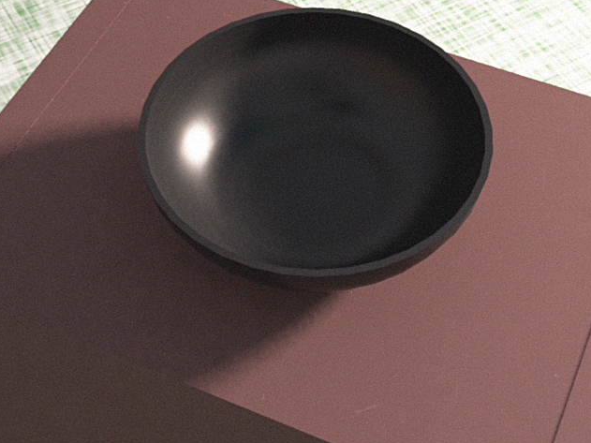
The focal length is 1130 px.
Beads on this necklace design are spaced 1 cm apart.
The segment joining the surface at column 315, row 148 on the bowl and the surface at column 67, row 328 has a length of 13 cm.
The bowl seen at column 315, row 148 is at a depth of 49 cm.
